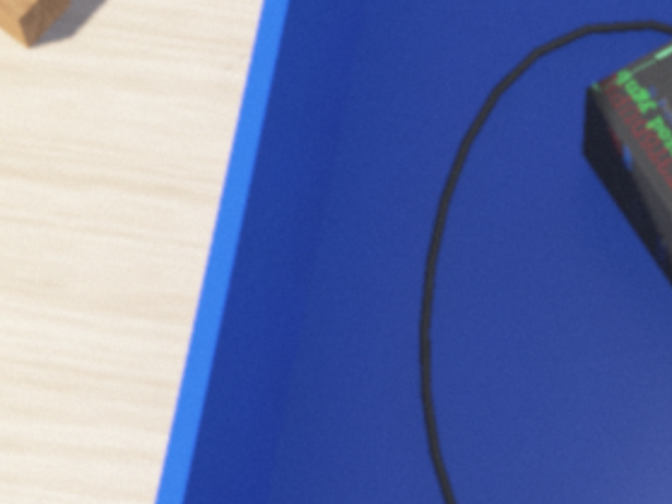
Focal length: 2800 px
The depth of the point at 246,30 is 100.1 cm.
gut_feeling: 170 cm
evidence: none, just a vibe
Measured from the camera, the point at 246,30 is 100.1 cm away.
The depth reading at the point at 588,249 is 95.9 cm.
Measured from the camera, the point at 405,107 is 98.3 cm away.
